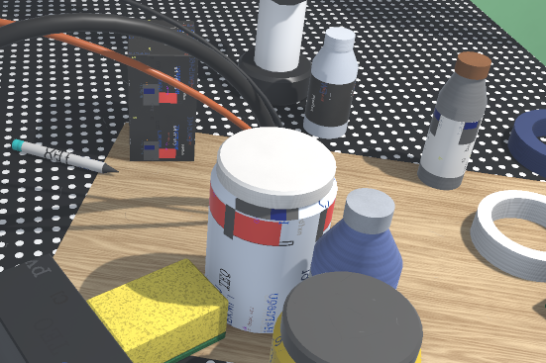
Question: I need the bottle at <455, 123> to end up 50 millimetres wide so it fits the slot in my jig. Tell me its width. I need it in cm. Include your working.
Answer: Distance from the camera ≈ 67.7 cm
Edge pixels: (433, 114), (479, 127)
Size in pixels = √((479 - 433)² + (127 - 114)²) = 48 px
Focal length ≈ 720 px
Physical size = distance from the camera · size in pixels / focal length = 67.7 · 48 / 720 = 4.5 cm
